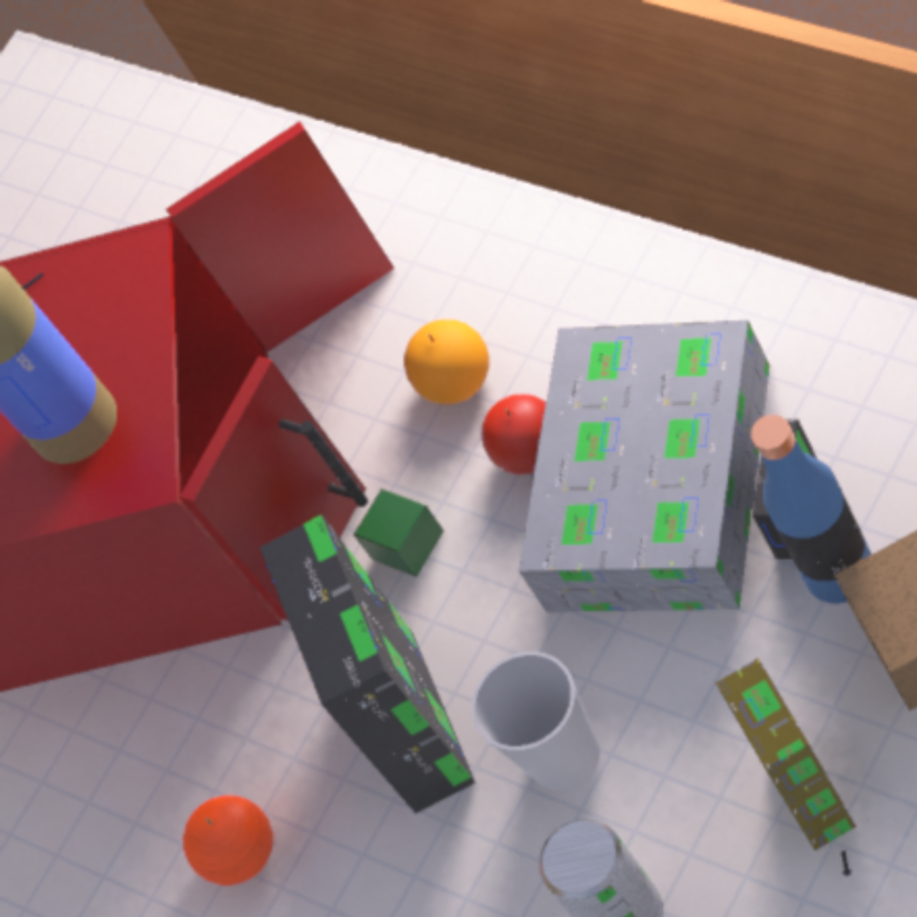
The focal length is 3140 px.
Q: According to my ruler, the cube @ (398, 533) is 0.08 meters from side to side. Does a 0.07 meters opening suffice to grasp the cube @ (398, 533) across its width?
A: No.
